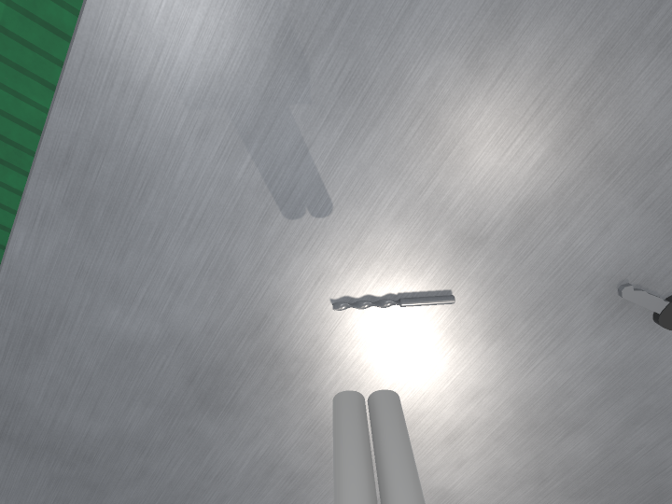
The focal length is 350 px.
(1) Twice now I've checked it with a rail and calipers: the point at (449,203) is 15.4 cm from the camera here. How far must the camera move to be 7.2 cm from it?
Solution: 8.2 cm
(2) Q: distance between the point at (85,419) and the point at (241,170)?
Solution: Approximately 16.5 cm
